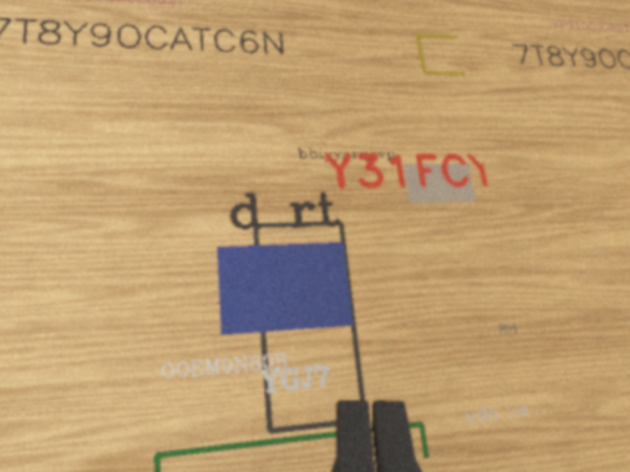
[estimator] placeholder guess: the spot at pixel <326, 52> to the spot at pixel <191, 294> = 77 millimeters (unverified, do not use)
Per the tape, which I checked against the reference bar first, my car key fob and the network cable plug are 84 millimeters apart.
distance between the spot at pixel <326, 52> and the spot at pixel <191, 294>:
134 millimeters.
